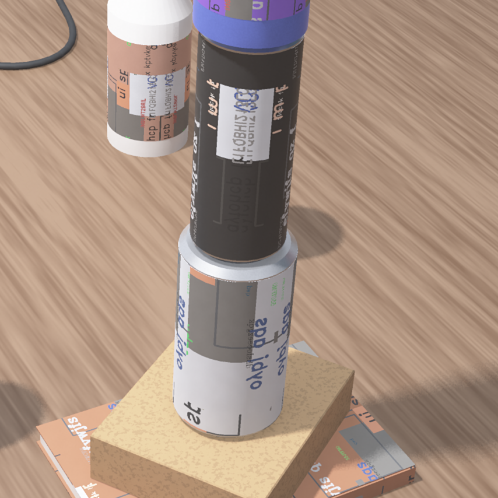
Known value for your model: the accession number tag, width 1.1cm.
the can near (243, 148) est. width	5.2cm
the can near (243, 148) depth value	74.5cm
